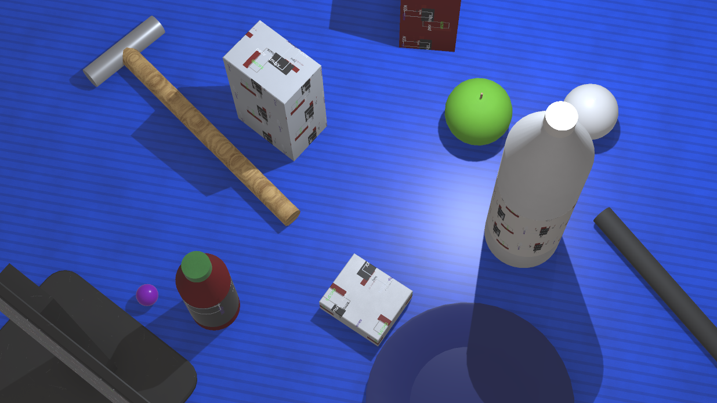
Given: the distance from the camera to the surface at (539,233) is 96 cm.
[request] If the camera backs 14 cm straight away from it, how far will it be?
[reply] 110 cm.
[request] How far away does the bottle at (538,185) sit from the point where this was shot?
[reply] About 87.1 cm.
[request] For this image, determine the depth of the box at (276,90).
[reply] About 98 cm.
